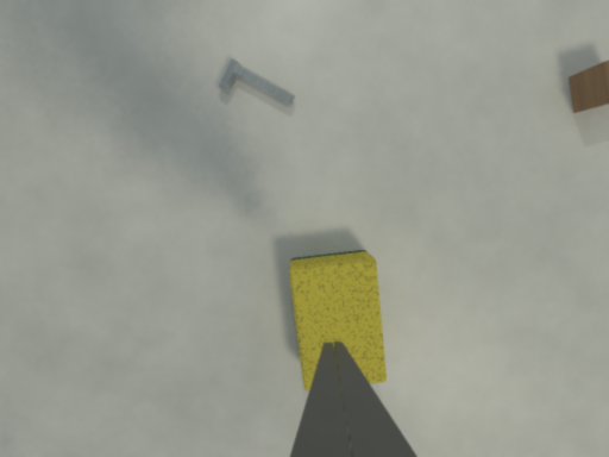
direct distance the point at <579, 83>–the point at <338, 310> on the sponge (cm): 23
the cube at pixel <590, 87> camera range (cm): 19
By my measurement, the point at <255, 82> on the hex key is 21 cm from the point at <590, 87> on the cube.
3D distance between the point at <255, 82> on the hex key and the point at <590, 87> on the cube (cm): 21
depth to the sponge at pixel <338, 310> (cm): 18
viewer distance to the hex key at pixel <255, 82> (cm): 18
